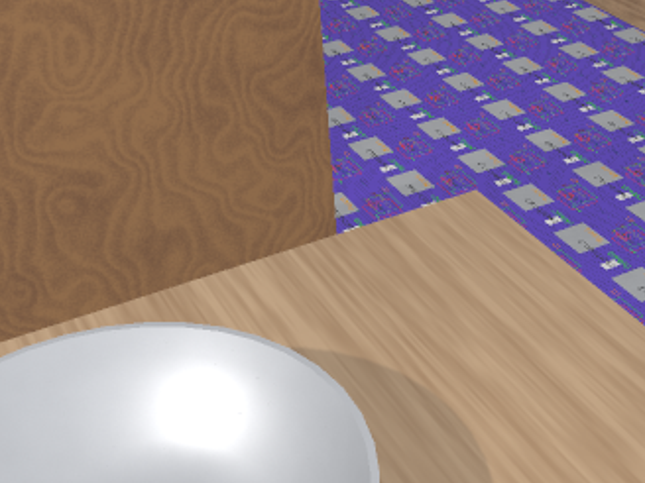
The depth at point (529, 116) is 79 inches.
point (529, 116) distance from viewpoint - 79 inches.
